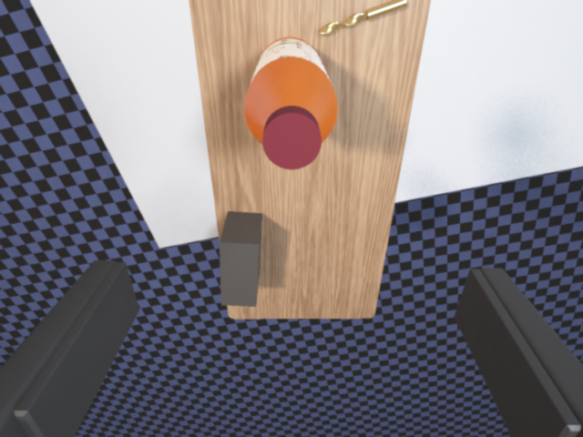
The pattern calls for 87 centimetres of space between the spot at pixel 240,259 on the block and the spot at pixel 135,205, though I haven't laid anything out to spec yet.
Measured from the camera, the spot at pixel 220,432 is 231 centimetres away.
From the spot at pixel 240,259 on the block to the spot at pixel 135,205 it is 118 centimetres.
